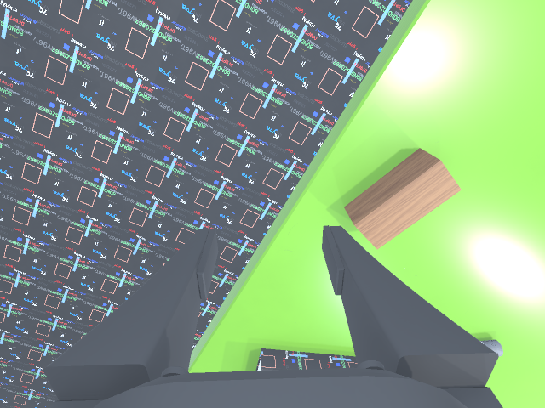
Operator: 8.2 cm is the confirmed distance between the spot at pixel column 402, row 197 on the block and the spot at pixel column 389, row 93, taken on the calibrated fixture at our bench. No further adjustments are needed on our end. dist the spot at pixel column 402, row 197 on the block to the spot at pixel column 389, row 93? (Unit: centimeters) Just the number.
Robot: 8.2
